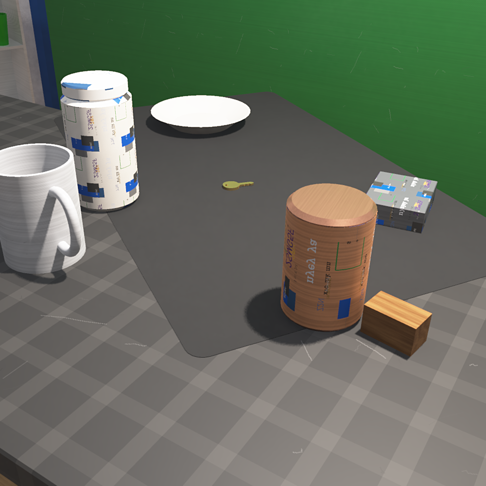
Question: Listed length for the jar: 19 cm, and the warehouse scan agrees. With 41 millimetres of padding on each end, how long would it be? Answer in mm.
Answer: 272

